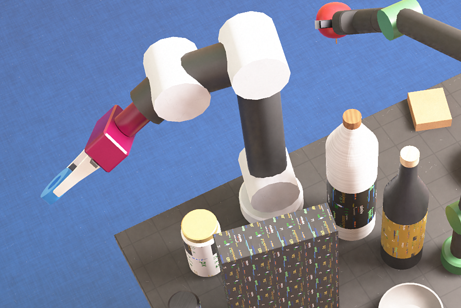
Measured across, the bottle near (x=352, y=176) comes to 0.09 metres.
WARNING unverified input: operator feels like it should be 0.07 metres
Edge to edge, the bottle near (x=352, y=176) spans 0.09 metres.
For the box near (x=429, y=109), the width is 0.07 metres.
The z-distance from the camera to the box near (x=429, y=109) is 1.98 metres.
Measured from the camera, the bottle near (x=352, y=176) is 1.69 metres away.
